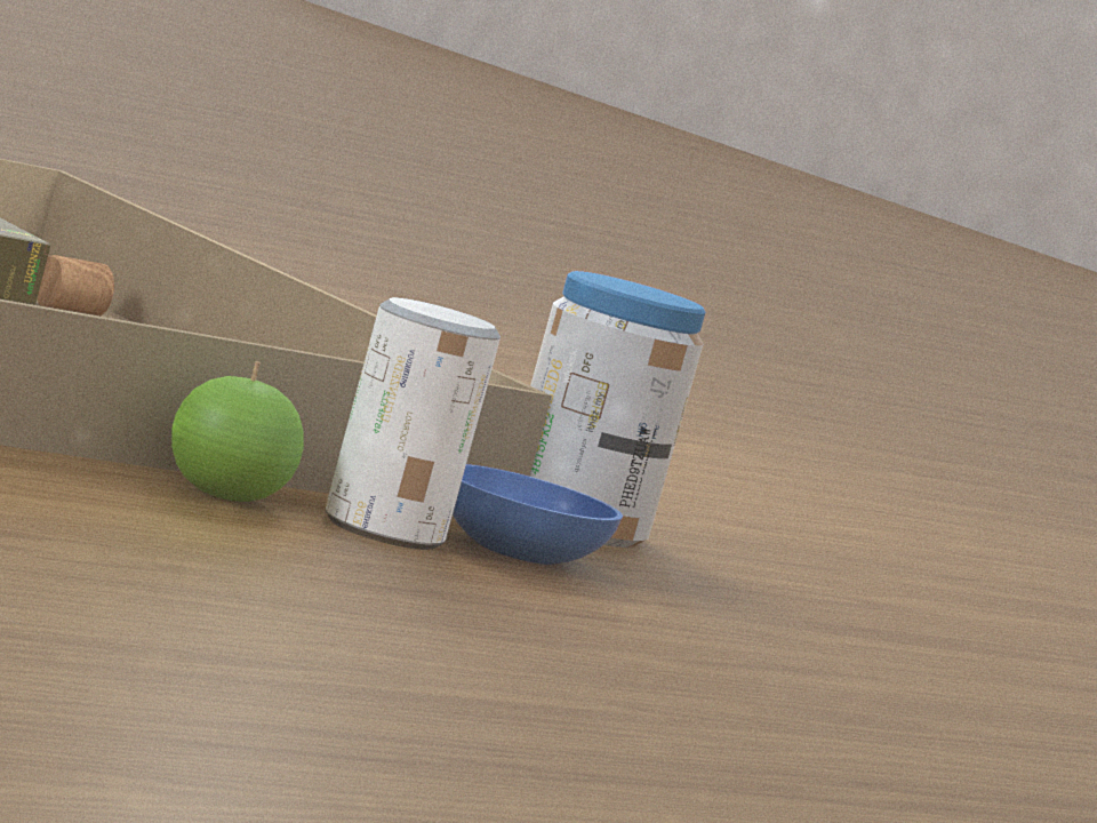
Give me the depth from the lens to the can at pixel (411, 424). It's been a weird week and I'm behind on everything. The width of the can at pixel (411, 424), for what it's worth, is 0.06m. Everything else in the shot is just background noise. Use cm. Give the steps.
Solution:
Physical span: about 6.0 cm (your figure)
Edge pixels: (353, 408), (471, 440)
Span in pixels = sqrt((471 - 353)^2 + (440 - 408)^2) = 122 px
Focal length: about 3940 px
Distance from the camera = focal length * physical span / span in pixels = 3940 * 6.0 / 122 = 193.8 cm
